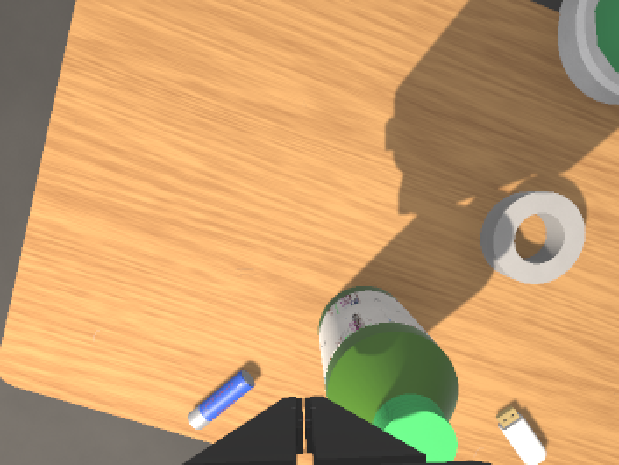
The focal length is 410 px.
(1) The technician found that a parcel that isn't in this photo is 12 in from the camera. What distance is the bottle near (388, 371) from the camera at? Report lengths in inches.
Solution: 6.6 in
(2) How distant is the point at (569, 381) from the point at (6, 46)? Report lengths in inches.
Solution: 17 in
